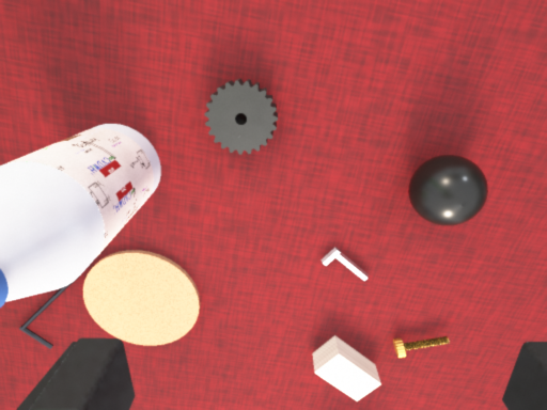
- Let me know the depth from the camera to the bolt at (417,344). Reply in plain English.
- 277 mm, roughly.
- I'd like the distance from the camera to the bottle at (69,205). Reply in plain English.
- Somewhere near 136 mm.
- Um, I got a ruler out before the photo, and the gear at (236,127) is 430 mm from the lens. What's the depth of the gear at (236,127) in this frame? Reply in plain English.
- You said it's 430 mm.
